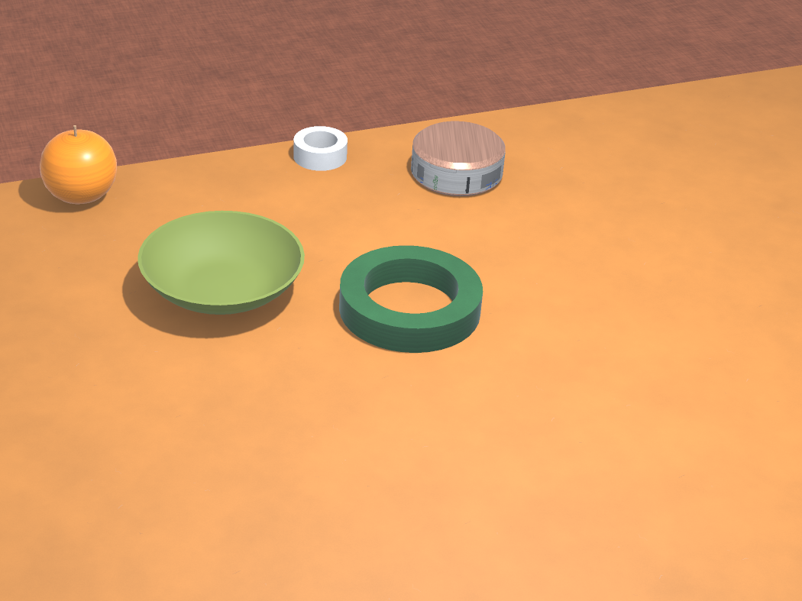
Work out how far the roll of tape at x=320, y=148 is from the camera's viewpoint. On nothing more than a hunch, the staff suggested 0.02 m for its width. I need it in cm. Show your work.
True size ≈ 5.0 cm
Edge pixels: (293, 148), (347, 148)
Apparent size = 347 - 293 = 54 px
Focal length ≈ 1450 px
Depth = focal length × true size / apparent size = 1450 × 5.0 / 54 = 134.3 cm
